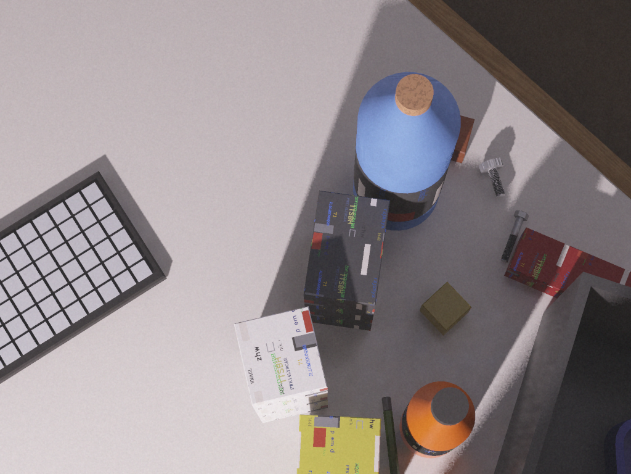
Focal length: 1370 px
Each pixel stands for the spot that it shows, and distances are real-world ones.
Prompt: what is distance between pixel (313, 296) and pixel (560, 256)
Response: ~27.3 cm

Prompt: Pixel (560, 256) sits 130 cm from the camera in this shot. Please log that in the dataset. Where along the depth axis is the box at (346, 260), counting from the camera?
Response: The depth is 118.6 cm.

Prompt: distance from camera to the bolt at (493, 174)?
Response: That's 134.2 cm.

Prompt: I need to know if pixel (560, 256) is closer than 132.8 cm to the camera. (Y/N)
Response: Y

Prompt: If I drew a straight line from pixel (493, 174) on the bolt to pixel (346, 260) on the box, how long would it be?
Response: It comes to 23 cm.

